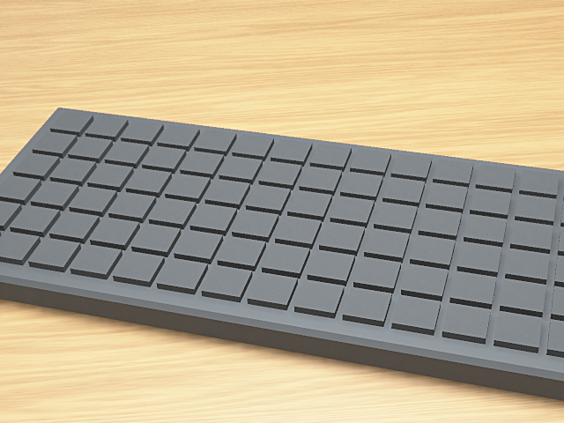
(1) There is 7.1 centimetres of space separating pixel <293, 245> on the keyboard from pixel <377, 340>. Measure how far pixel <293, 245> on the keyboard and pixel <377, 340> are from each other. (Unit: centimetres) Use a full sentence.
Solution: A string stretched from pixel <293, 245> on the keyboard to pixel <377, 340> would measure 7.1 centimeters.
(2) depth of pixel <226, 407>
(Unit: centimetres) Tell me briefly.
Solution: The depth of pixel <226, 407> is 40.3 centimeters.
